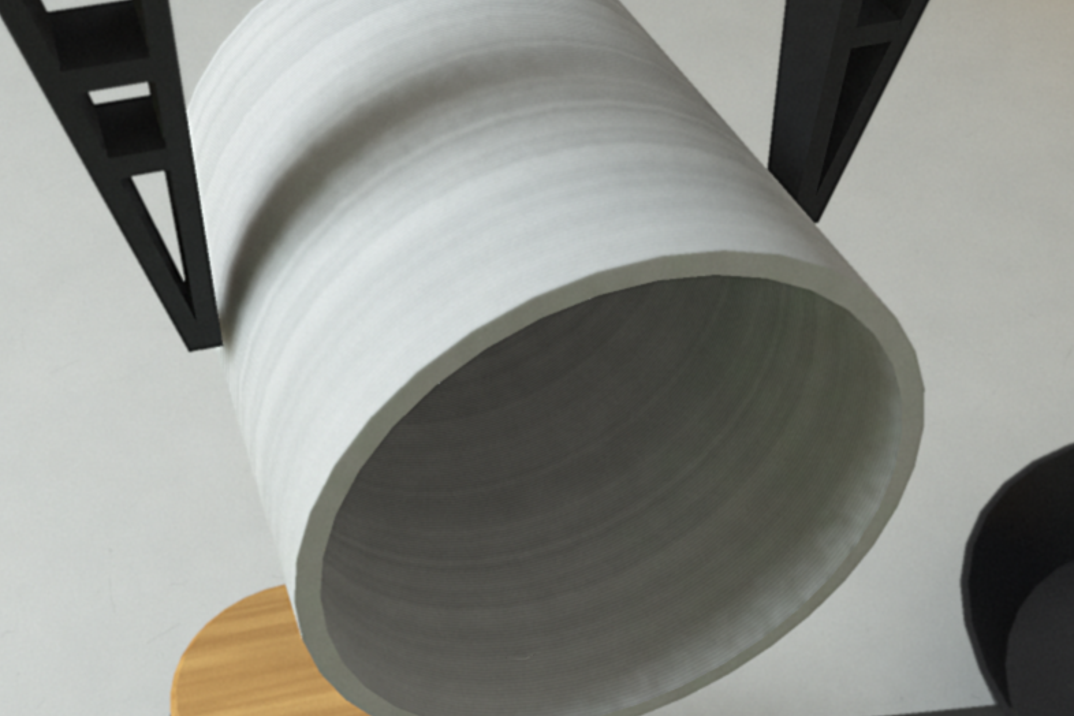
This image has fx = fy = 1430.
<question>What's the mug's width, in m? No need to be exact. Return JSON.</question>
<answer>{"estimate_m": 0.07}</answer>
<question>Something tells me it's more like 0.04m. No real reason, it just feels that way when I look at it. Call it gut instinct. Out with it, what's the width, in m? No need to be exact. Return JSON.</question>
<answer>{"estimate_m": 0.07}</answer>
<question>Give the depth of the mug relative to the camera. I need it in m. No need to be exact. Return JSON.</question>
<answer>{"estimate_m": 0.23}</answer>
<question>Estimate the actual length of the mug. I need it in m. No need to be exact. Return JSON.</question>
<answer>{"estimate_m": 0.11}</answer>
